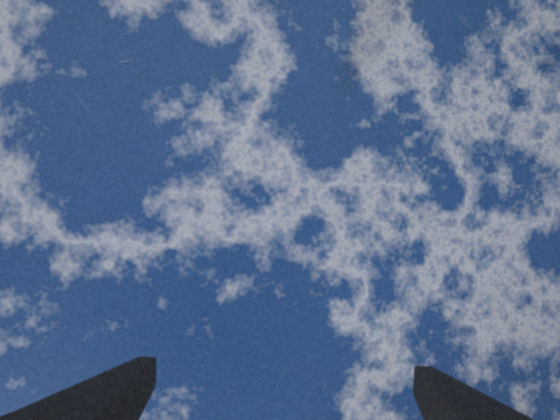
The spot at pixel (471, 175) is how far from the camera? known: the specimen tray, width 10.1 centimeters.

Approximately 24.5 centimeters.

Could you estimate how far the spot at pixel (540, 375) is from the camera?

Somewhere near 25 centimeters.

